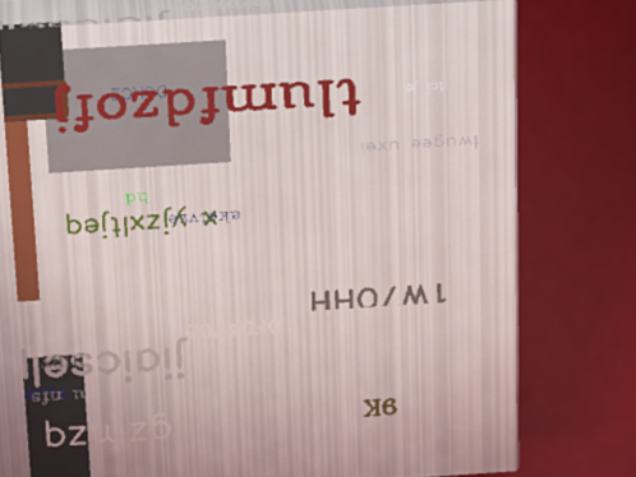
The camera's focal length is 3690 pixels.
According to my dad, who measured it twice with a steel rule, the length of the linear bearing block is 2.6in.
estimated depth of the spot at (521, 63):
48in
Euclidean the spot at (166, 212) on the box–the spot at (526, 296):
6in
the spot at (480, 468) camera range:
43in
